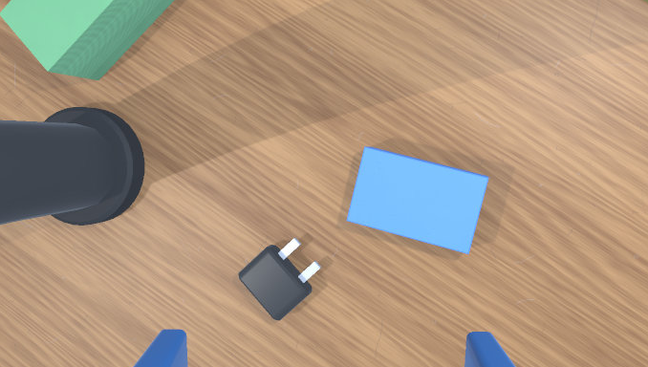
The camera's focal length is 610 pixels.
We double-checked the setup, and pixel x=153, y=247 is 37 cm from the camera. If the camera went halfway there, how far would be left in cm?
18.5 cm

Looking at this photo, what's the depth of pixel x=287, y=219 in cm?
35 cm

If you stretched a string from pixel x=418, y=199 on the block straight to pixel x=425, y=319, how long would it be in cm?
7.1 cm

